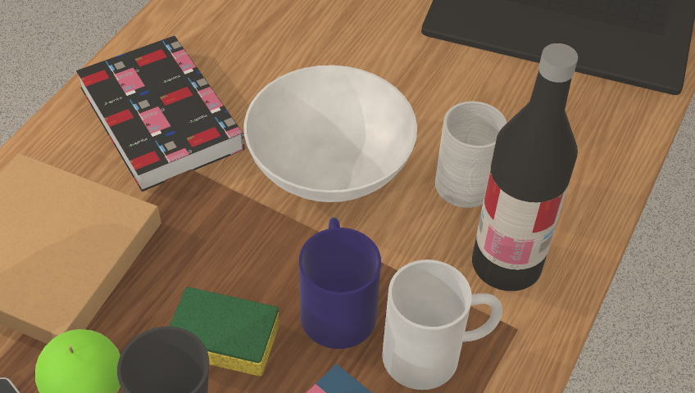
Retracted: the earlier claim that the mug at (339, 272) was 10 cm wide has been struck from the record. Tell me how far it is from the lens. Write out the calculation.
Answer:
Physical size ≈ 7.5 cm
Edges: (299, 282), (379, 282)
Size in pixels = 379 - 299 = 80 px
Focal length ≈ 990 px
Distance = focal length · physical size / size in pixels = 990 · 7.5 / 80 = 92.8 cm
